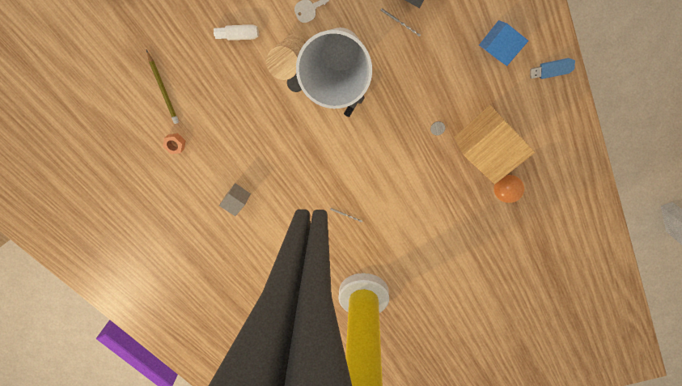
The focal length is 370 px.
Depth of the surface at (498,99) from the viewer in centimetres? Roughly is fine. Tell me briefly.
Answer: 49 cm from the camera.
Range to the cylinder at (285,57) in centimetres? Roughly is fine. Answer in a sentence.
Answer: I'd estimate 40 cm.
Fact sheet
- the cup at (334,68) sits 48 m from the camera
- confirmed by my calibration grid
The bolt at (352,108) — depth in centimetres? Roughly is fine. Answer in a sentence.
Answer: The camera is 49 cm from the bolt at (352,108).
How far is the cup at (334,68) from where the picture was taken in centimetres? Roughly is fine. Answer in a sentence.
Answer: Roughly 48 cm. The 48 m figure must have the wrong number or unit.
